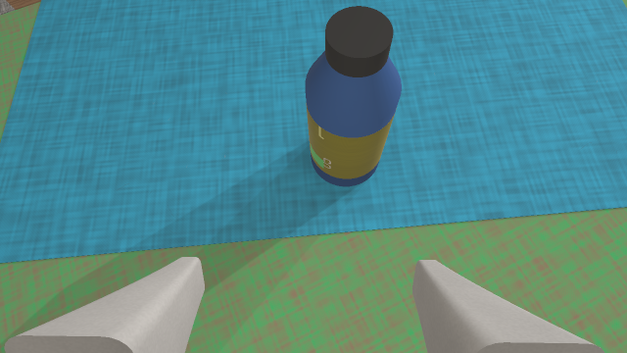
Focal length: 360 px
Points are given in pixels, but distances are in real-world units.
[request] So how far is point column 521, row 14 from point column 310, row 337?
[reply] 32.4 centimeters
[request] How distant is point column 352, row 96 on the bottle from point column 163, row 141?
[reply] 17.5 centimeters
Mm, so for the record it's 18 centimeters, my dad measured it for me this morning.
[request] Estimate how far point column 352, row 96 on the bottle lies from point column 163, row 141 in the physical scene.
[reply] 18 centimeters
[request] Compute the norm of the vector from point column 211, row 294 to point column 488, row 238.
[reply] 19.6 centimeters
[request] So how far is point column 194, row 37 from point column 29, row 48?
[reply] 15.3 centimeters
